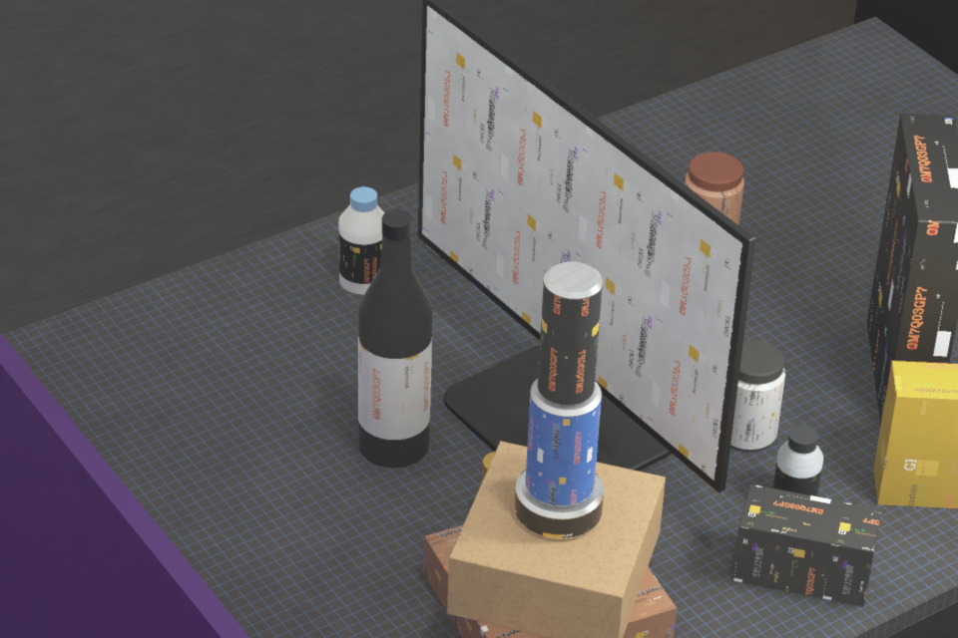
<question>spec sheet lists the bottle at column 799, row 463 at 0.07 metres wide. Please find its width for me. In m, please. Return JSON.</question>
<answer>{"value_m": 0.07}</answer>
